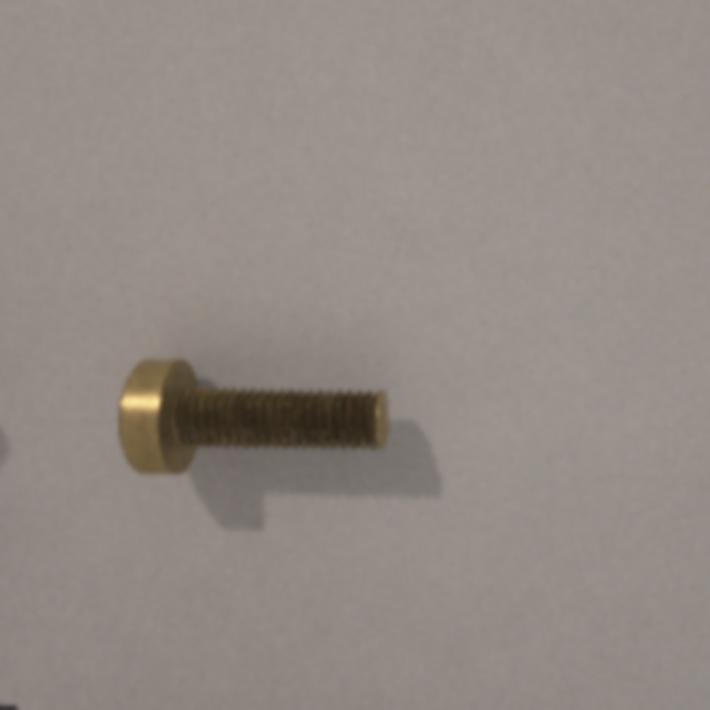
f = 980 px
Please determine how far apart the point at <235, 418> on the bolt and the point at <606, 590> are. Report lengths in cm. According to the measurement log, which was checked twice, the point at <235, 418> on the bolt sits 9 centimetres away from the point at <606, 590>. 9 centimetres
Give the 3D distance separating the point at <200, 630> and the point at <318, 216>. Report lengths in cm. Roughly 10 centimetres
